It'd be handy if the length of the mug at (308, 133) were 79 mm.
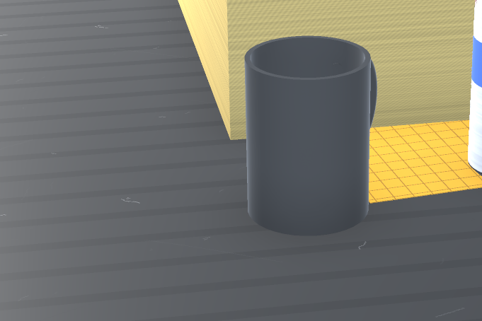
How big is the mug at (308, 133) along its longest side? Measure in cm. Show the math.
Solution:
Distance from the camera ≈ 81.0 cm
Edges: (311, 36), (311, 235)
Span in pixels = 235 - 36 = 199 px
Focal length ≈ 1460 px
Physical span = distance from the camera * span in pixels / focal length = 81.0 * 199 / 1460 = 11.0 cm
